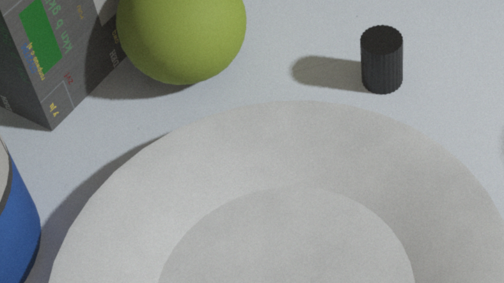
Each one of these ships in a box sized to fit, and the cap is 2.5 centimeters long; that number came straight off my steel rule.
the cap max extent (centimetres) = 2.5
